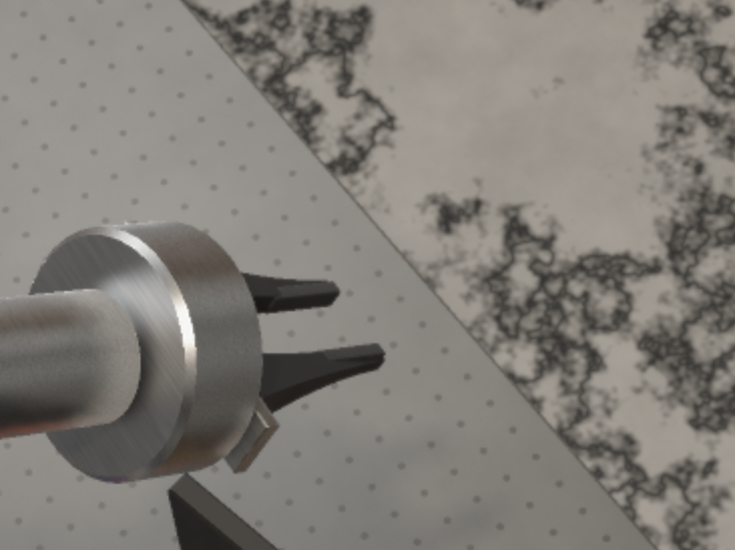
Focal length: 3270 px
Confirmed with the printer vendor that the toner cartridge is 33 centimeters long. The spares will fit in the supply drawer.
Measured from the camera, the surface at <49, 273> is 103 centimeters away.
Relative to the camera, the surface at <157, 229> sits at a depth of 102 centimeters.
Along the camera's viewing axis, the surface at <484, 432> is 147 centimeters out.
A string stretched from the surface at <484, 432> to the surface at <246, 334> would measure 47 centimeters.
